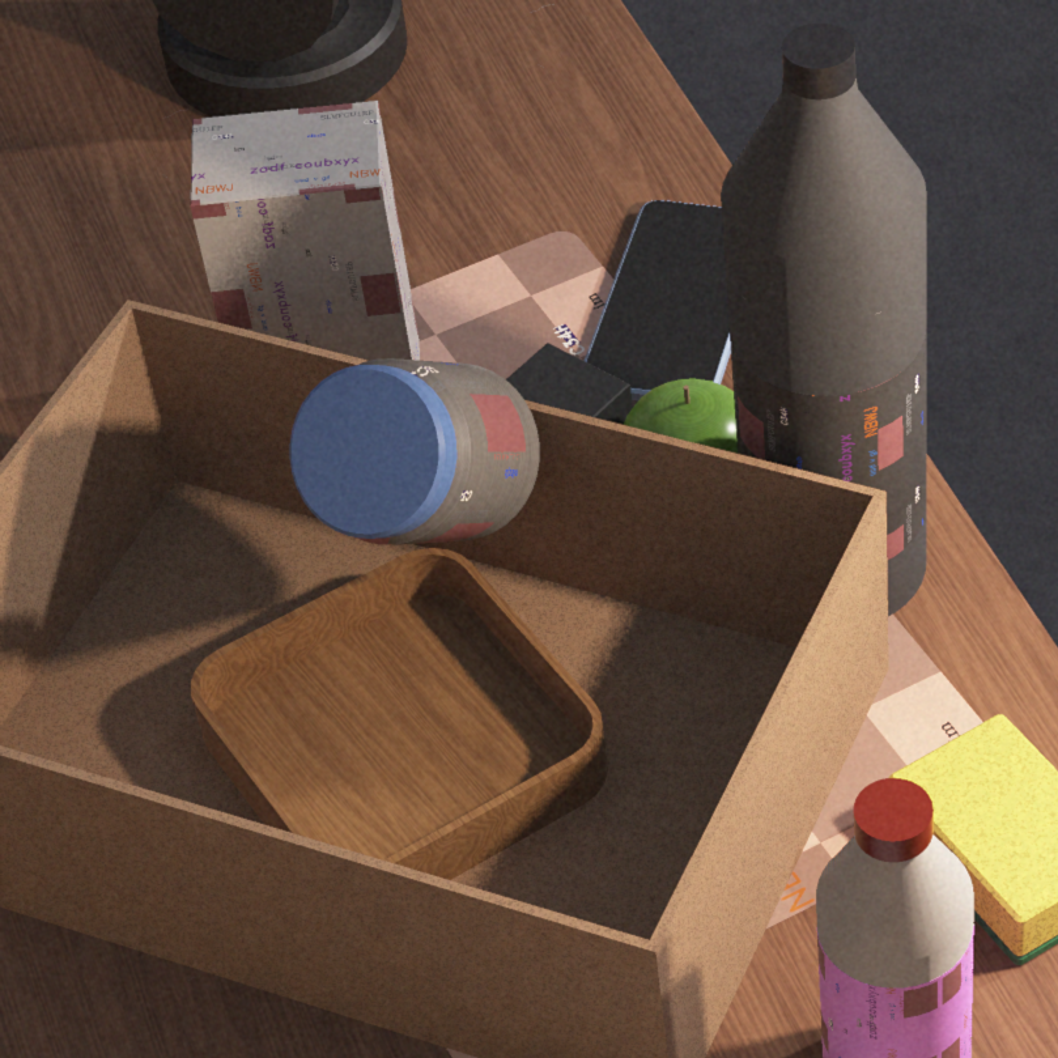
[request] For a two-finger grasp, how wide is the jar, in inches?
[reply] 3.1 inches
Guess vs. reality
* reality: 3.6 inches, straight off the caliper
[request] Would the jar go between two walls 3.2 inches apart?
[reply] no
